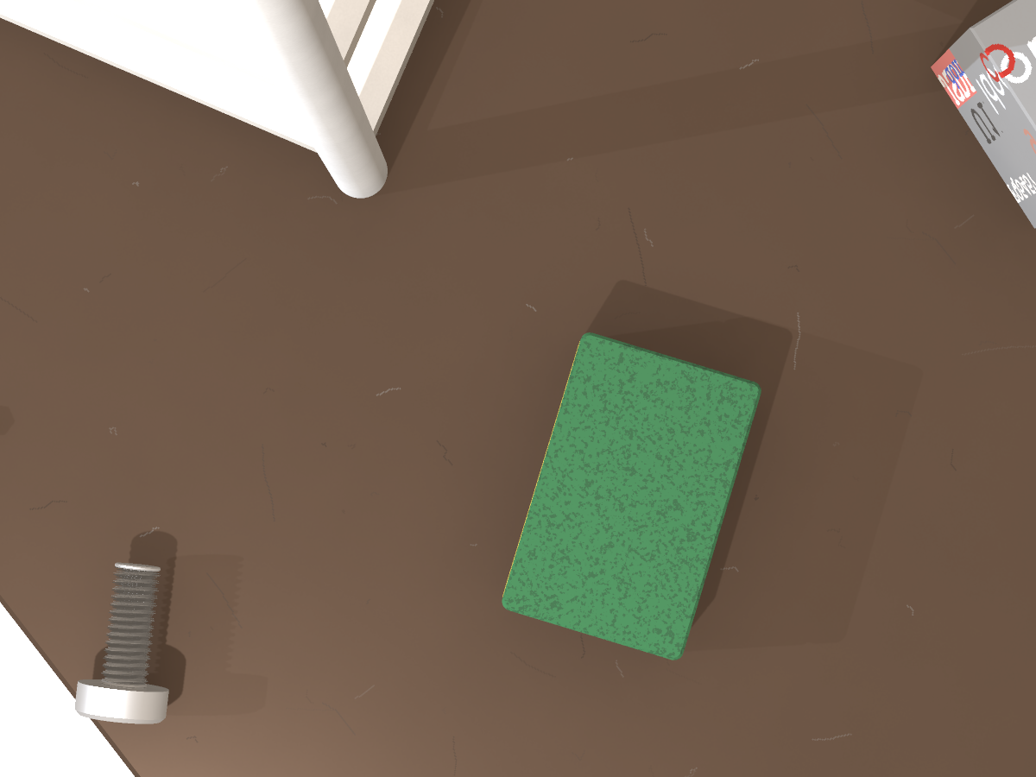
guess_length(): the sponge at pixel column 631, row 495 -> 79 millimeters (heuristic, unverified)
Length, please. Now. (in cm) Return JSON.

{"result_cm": 9.5}

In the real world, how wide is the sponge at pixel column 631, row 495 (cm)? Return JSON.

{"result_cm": 6.2}

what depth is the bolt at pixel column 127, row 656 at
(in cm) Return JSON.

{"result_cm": 79.6}

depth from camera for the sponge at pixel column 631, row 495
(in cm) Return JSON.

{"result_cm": 78.2}

